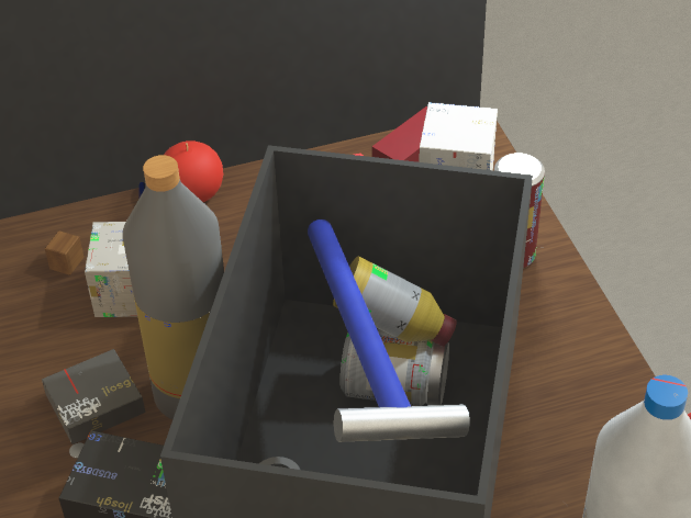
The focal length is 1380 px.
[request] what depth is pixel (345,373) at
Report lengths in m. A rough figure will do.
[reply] 1.4 m
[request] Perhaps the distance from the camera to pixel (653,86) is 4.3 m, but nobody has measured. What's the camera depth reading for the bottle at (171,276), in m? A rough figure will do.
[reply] 1.2 m
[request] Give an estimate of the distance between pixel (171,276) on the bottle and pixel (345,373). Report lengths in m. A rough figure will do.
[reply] 0.2 m
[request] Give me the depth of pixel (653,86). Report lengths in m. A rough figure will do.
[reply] 3 m
